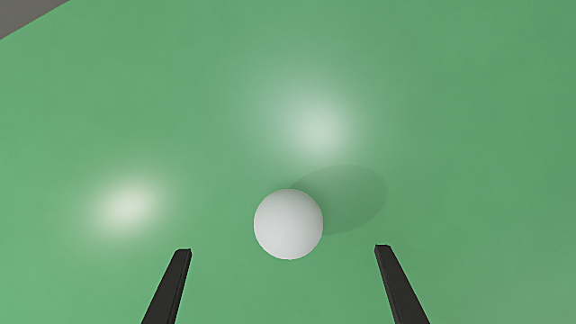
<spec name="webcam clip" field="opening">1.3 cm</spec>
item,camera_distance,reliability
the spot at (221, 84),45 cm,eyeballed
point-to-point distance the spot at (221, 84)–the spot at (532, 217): 33.2 cm
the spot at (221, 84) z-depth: 33.9 cm
